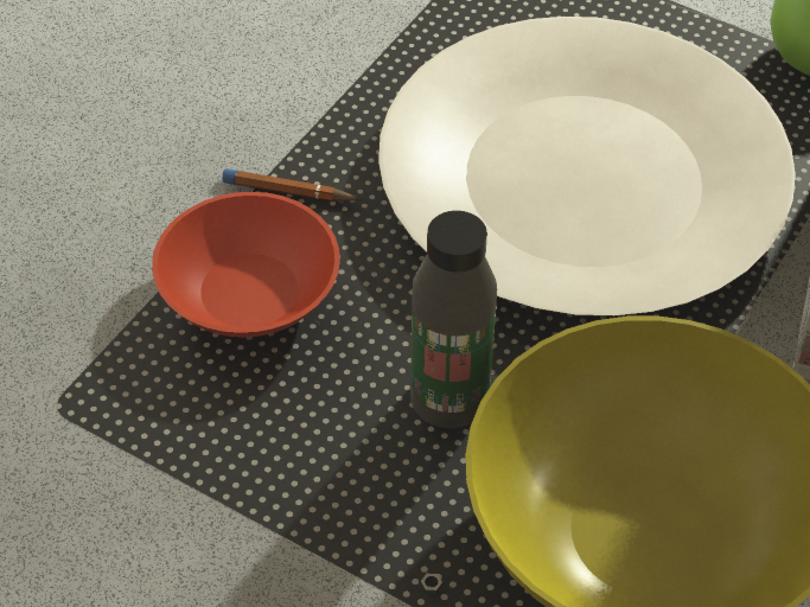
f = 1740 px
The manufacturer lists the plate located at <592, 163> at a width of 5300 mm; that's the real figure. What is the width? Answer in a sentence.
I think there's been a mix-up: it looks like 253 mm, not 5300 mm.
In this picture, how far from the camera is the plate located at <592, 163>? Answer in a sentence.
I'd say 1088 mm.
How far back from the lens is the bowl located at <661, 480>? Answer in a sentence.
The camera is 938 mm from the bowl located at <661, 480>.
